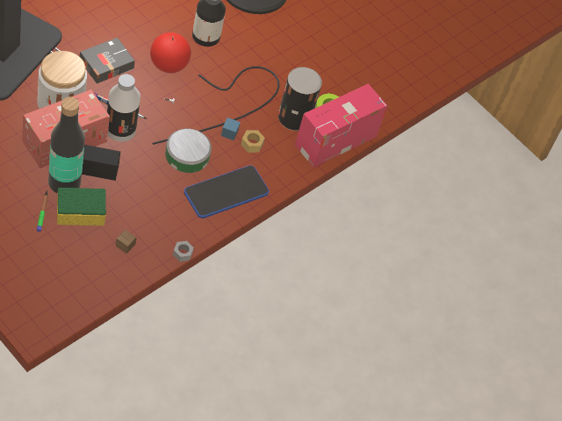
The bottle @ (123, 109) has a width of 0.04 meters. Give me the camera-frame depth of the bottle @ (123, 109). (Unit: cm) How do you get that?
True size = 4.0 cm (from the question)
Opposite edges: (108, 106), (138, 109)
Apparent size = sqrt((138 - 108)**2 + (109 - 106)**2) = 30 px
Focal length ~ 1440 px
Depth = focal length * true size / apparent size = 1440 * 4.0 / 30 = 192.0 cm
